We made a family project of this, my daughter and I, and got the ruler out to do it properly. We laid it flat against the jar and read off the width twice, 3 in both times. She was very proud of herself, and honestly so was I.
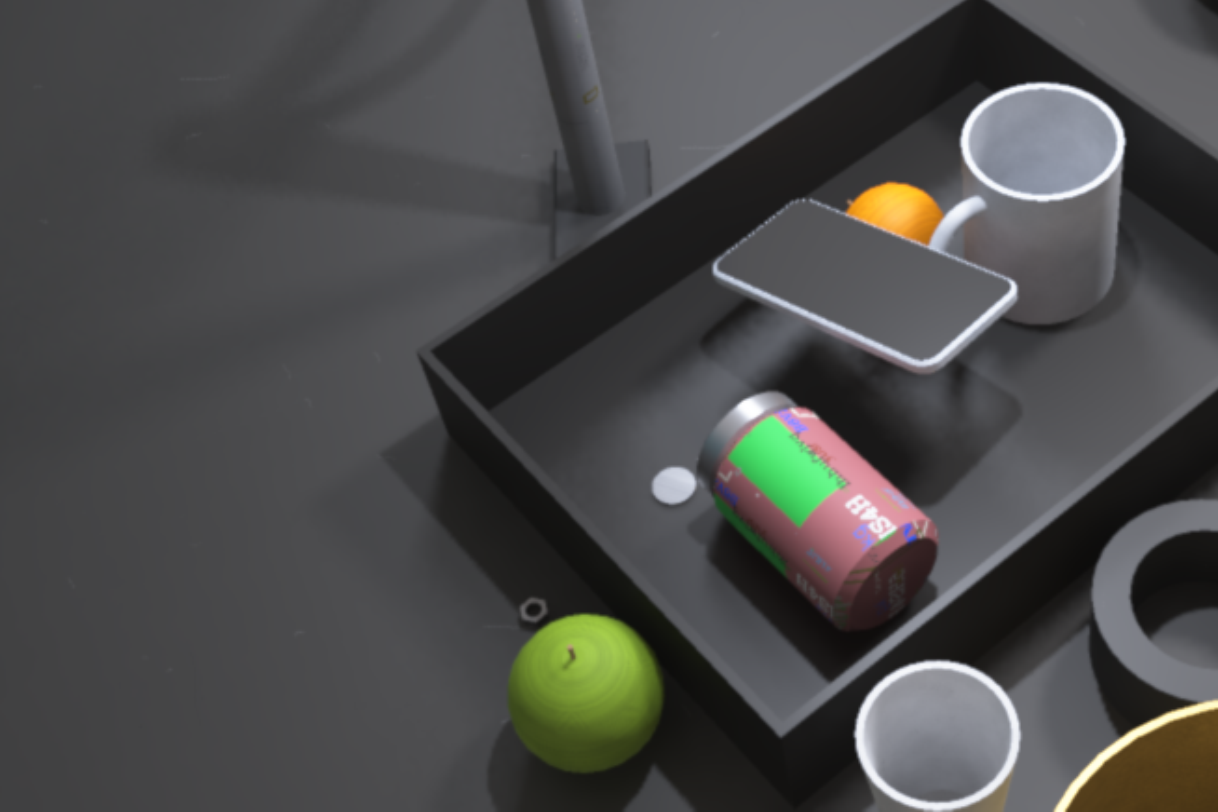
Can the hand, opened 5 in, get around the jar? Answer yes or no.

Yes

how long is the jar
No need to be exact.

Roughly 6 in

